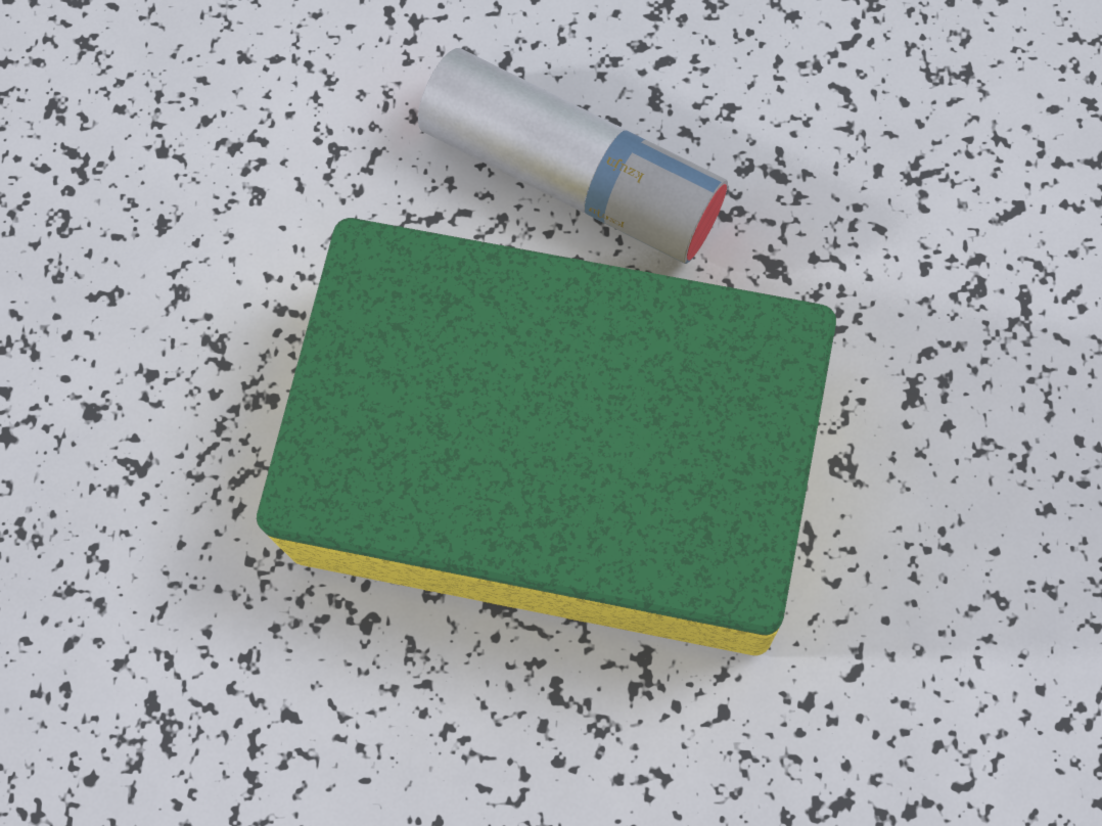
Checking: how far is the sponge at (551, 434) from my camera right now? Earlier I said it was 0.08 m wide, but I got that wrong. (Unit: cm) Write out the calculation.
Physical span ≈ 7.4 cm
Opposite edges: (512, 607), (576, 259)
Span in pixels = √((576 - 512)² + (607 - 259)²) = 354 px
Focal length ≈ 1590 px
Distance from the camera = focal length × physical span / span in pixels = 1590 × 7.4 / 354 = 33.2 cm
